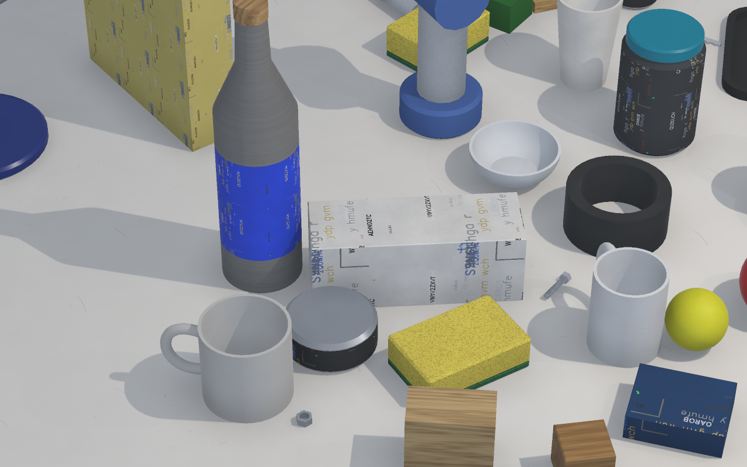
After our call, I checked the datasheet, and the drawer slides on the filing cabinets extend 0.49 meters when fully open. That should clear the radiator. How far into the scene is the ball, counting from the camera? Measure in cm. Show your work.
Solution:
Real size ≈ 5.6 cm
Endpoints: (668, 333), (724, 305)
Apparent size = √((724 − 668)² + (333 − 305)²) = 63 px
Focal length ≈ 2000 px
Distance from the camera = focal length × real size ÷ apparent size = 2000 × 5.6 ÷ 63 = 177.8 cm
